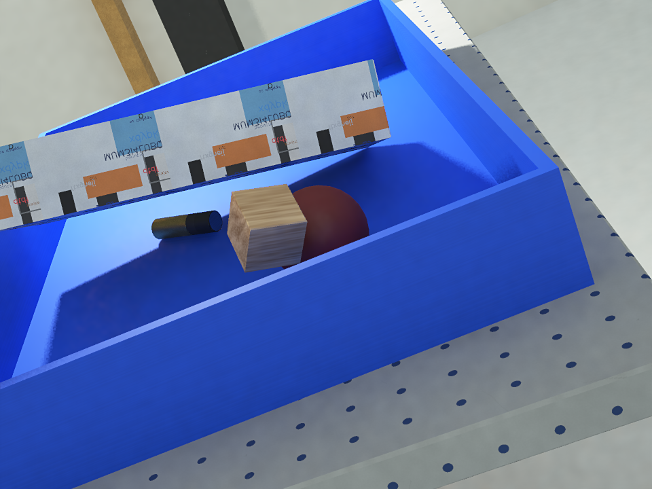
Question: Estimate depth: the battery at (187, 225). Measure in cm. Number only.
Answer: 88.3

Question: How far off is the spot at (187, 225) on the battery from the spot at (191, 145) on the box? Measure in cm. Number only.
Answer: 17

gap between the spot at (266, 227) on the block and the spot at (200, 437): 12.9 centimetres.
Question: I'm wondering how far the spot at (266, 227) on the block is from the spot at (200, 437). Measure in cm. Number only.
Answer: 12.9

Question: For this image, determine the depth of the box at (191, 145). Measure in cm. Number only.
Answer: 72.5

